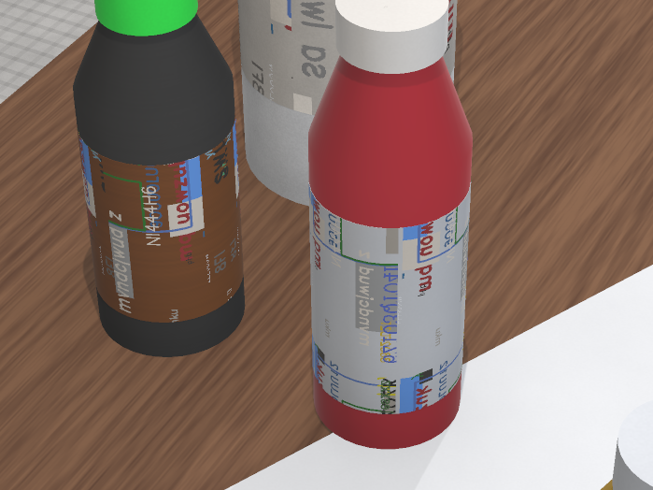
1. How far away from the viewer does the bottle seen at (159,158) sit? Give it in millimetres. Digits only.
554
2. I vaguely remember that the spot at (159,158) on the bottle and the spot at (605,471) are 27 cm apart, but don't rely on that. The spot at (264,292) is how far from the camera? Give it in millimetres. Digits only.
628
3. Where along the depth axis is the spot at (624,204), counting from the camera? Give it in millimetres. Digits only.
663
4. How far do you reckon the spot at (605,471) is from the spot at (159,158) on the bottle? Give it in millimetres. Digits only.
163
